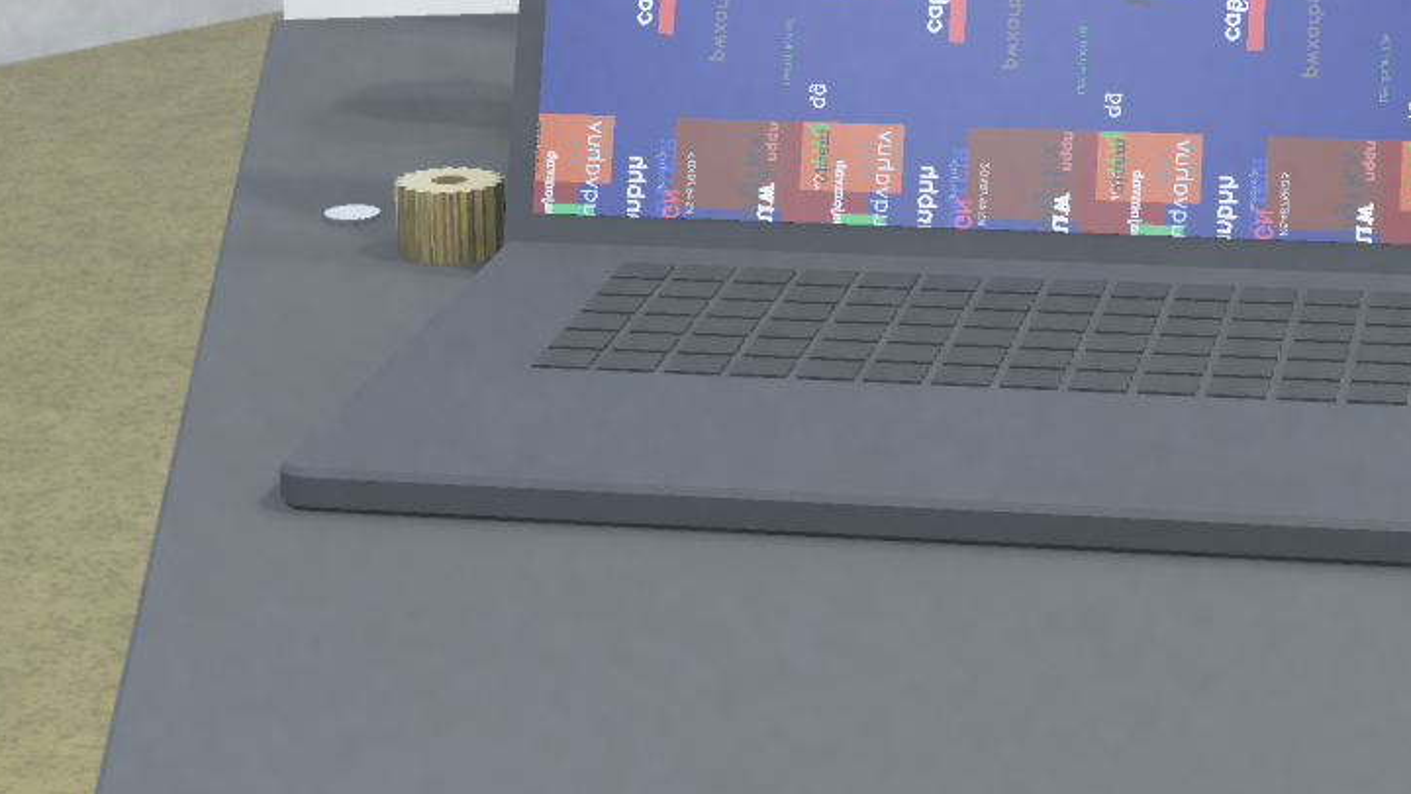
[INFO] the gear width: 0.1 feet
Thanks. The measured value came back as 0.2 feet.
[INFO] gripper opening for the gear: 0.2 feet
